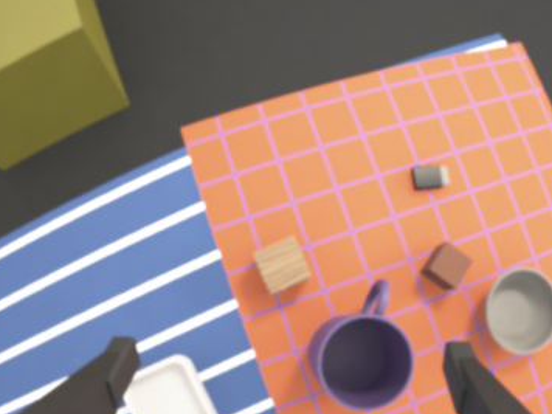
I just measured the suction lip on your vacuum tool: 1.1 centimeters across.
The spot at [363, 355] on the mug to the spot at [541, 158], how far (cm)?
~31.7 centimeters
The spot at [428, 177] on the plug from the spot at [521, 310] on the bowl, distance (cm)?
~18.1 centimeters
